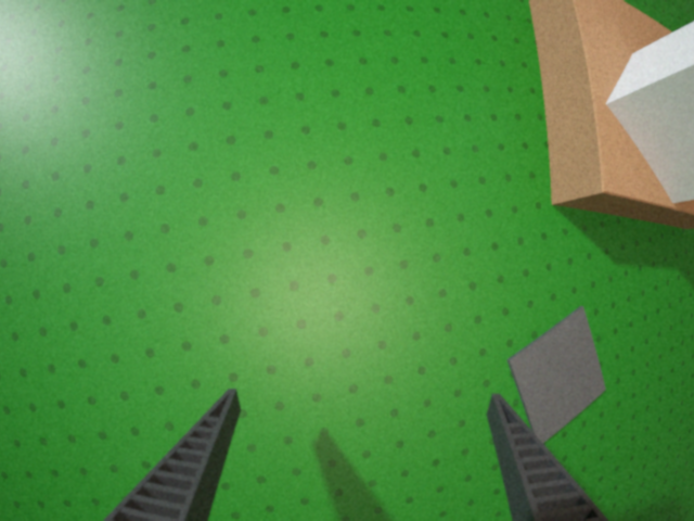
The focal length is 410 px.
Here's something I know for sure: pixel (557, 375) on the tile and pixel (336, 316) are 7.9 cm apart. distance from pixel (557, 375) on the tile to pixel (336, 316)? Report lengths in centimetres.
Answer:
7.9 centimetres.
